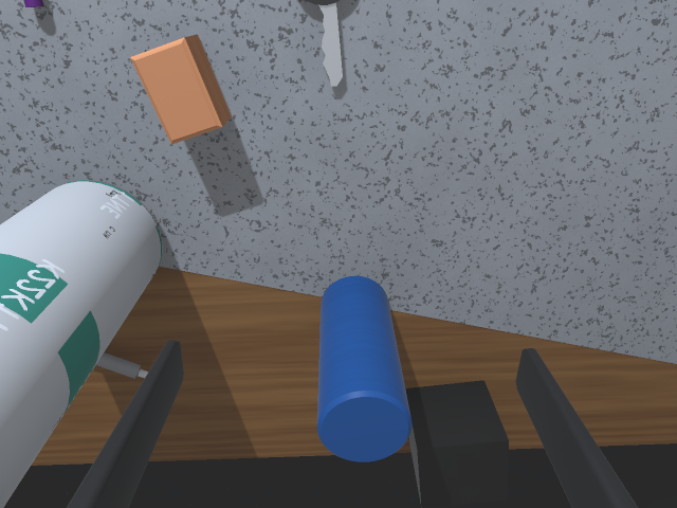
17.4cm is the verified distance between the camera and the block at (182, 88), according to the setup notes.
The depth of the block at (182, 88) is 17.4cm.
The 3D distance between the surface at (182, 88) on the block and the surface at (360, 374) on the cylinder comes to 11.3cm.
